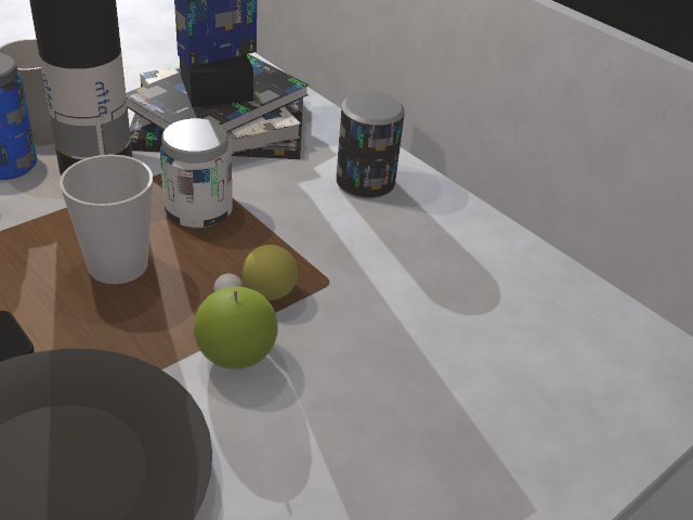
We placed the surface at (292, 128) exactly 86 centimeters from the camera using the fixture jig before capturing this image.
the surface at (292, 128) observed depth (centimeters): 86
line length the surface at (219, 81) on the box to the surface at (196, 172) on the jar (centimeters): 15.4
